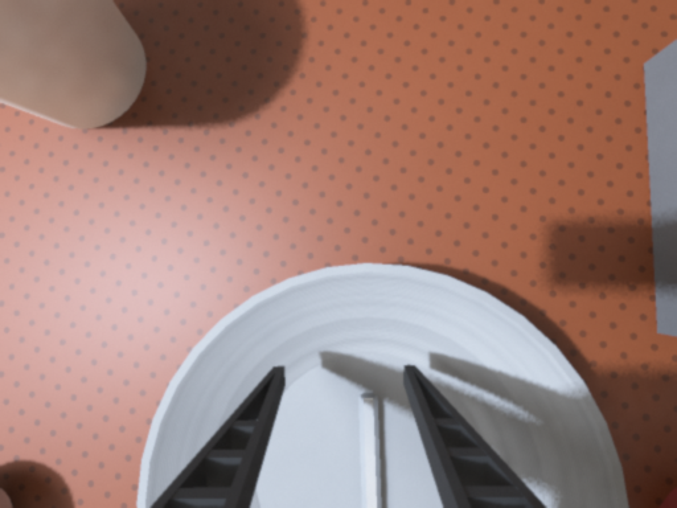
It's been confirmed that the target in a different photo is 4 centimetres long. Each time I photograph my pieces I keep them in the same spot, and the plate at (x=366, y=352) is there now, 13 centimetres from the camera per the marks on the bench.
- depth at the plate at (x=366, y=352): 13 centimetres.
